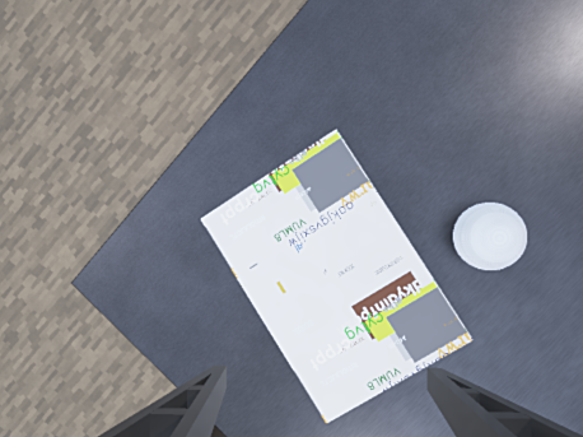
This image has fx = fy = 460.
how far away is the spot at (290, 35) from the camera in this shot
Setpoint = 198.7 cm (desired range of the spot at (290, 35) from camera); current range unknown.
Close to 44.2 cm.

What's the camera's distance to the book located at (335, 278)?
Close to 41.9 cm.

